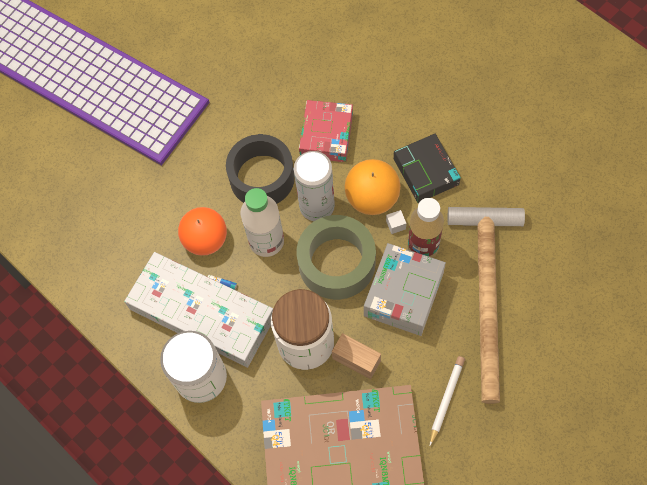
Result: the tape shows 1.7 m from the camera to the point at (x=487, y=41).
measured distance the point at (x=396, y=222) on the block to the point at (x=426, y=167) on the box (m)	0.1
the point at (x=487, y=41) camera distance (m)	1.7
